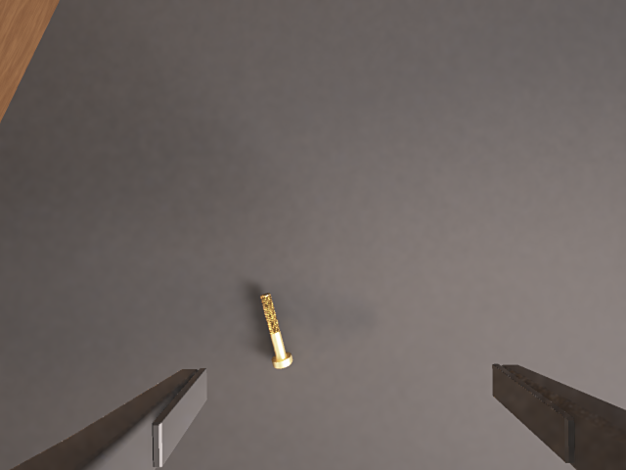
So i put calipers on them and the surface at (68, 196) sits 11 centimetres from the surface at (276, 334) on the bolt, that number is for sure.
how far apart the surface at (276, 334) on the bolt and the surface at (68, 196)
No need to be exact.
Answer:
11 centimetres
